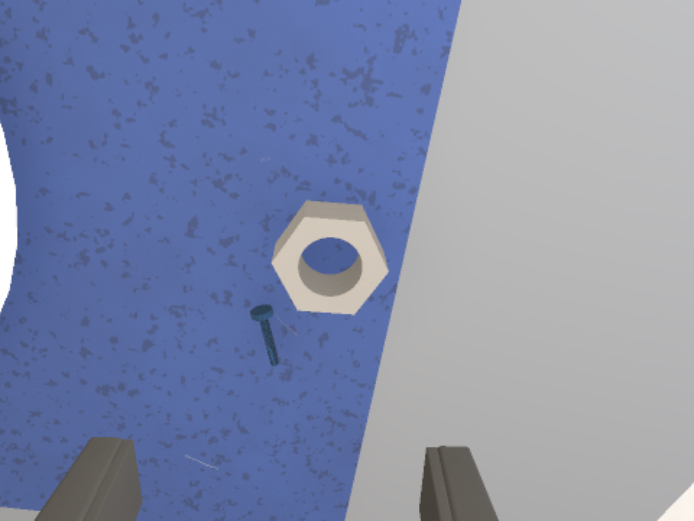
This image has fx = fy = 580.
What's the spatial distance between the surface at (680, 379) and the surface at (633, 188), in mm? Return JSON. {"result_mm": 99}
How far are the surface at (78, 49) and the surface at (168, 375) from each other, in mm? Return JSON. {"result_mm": 139}
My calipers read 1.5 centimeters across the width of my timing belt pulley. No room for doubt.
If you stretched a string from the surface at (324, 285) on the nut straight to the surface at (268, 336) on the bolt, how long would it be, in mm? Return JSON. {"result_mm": 36}
